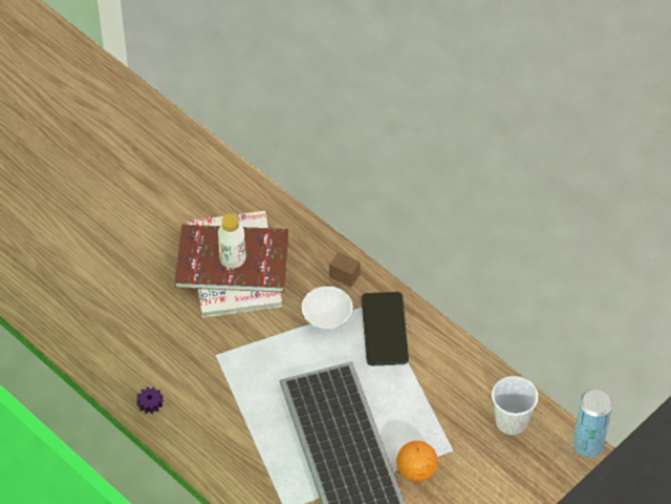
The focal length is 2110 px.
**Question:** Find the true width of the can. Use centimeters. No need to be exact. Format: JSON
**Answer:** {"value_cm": 5}

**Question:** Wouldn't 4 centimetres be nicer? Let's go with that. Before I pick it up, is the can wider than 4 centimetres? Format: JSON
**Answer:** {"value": true}

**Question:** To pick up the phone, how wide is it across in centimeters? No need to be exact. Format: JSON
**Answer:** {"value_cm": 7}

